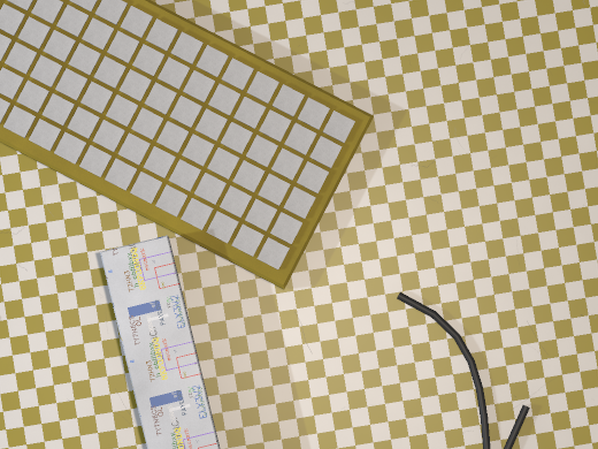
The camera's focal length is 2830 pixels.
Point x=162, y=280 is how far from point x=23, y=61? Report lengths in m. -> ~0.17 meters
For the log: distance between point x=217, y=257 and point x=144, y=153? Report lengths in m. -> ~0.09 meters
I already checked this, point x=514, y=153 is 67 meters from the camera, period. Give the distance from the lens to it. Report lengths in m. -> About 1.9 meters, going by the photo. Is 67 meters a typo?
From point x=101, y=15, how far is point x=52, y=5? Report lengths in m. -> ~0.03 meters
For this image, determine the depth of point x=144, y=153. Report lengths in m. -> ~1.88 meters
